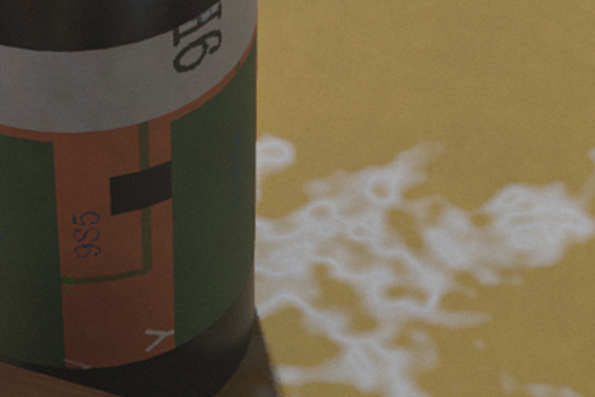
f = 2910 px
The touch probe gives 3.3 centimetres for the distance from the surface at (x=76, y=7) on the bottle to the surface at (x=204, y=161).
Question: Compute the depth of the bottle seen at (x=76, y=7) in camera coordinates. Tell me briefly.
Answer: That's 31.3 centimetres.

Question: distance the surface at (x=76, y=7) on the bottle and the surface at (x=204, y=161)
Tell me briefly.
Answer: The answer is 3.3 centimetres.

